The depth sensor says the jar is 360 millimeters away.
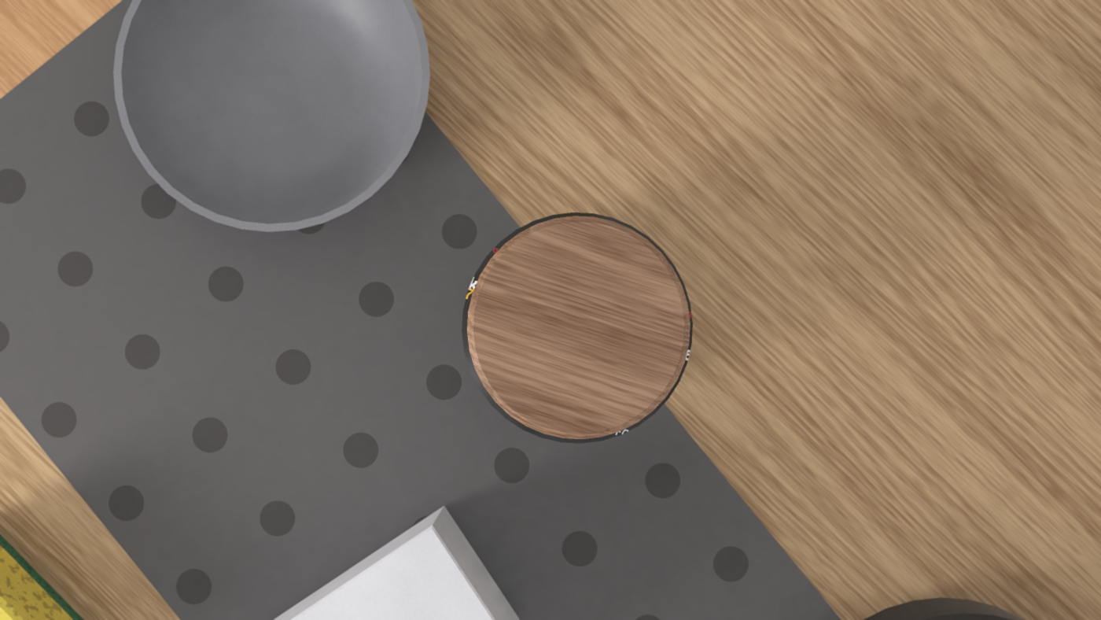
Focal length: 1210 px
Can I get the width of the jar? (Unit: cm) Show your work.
Depth ≈ 36.0 cm (your figure)
Edges: (474, 379), (679, 276)
Apparent size = √((679 - 474)² + (379 - 276)²) = 229 px
Actual size = depth × apparent size / focal length = 36.0 × 229 / 1210 = 6.8 cm
